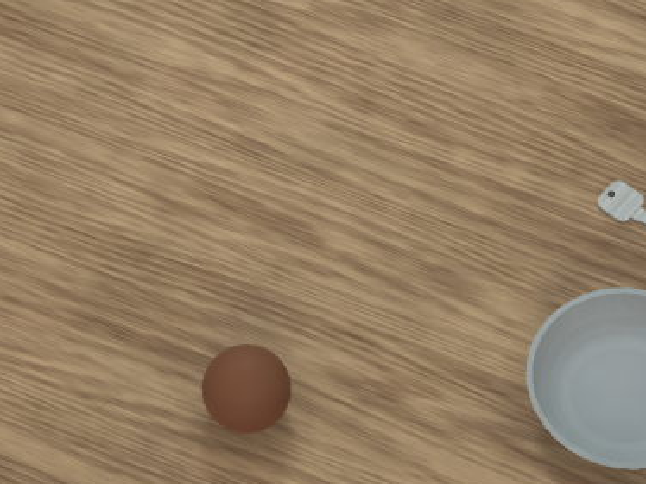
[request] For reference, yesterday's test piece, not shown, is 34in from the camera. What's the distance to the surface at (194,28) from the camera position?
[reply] The surface at (194,28) sits about 52in away.
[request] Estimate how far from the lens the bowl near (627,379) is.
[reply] The depth is 47.7in.
